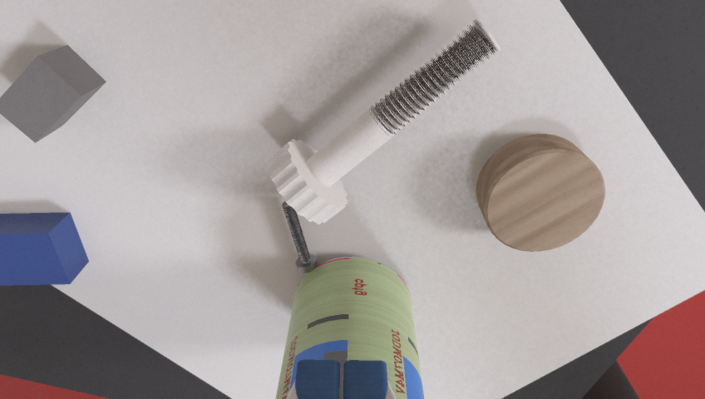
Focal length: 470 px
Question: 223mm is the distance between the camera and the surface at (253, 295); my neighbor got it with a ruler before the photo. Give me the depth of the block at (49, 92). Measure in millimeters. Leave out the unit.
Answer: 157

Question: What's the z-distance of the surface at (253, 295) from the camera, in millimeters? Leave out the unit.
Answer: 223

